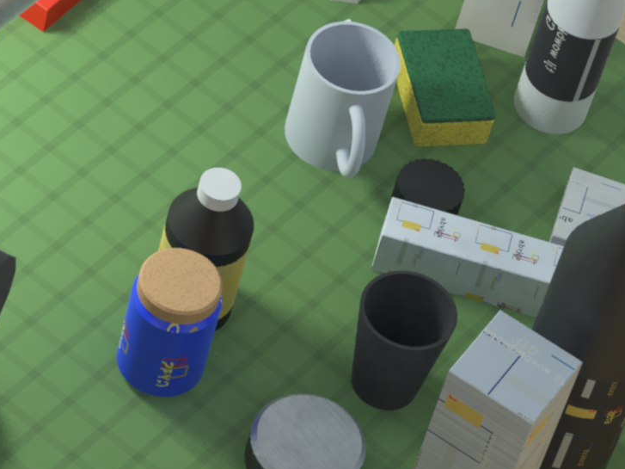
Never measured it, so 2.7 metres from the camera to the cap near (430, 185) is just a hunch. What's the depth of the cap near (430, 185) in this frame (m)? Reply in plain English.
That's 2.8 metres.
